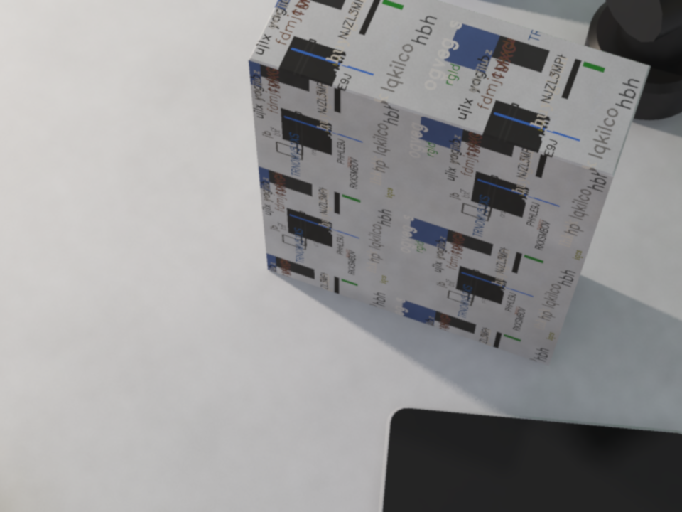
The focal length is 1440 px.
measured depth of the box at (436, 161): 61.7 cm.
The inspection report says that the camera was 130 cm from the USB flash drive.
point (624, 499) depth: 71.3 cm.
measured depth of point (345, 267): 74 cm.
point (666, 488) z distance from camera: 71.5 cm.
